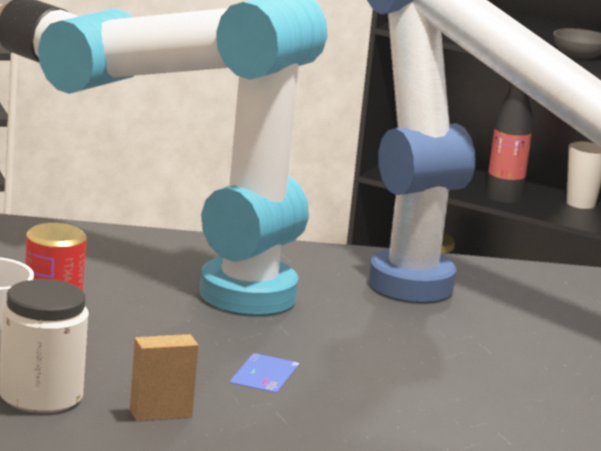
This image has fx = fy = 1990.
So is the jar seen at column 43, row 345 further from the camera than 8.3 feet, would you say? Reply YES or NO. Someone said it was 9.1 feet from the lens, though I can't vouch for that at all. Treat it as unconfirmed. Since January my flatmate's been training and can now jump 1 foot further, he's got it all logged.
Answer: NO
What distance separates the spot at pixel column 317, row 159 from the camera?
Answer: 15.6 feet
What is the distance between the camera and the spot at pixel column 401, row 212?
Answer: 7.9 feet
